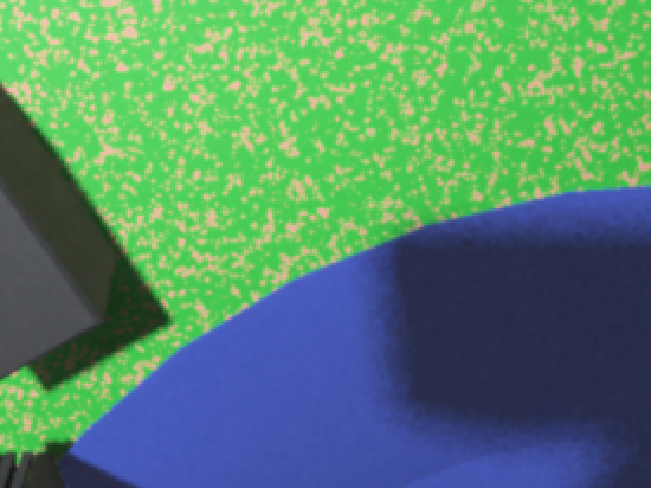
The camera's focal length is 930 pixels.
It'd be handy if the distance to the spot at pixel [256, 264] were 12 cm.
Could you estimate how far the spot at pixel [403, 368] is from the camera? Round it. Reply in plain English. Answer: The spot at pixel [403, 368] is at a depth of 16 cm.
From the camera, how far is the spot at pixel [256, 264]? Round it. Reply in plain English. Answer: Seen from the camera, the spot at pixel [256, 264] lies at a depth of 16 cm.
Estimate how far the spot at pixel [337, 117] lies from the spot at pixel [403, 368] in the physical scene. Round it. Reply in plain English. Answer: From the spot at pixel [403, 368] to the spot at pixel [337, 117] it is 4 cm.
